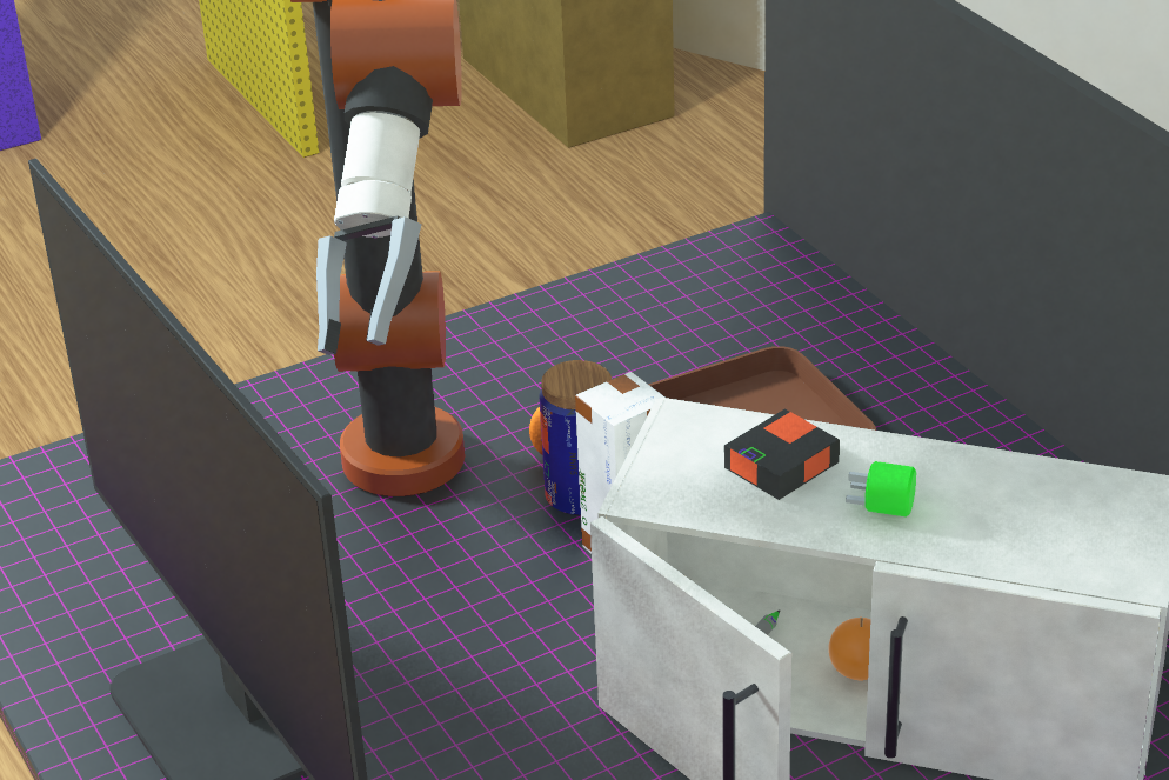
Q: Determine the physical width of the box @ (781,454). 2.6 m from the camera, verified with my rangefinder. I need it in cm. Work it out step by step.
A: Depth ~ 260.0 cm, as given
Endpoints: (742, 478), (820, 429)
Span in pixels = sqrt((820 - 742)**2 + (478 - 429)**2) = 92 px
Focal length ~ 2320 px
Real span = depth * span in pixels / focal length = 260.0 * 92 / 2320 = 10.3 cm
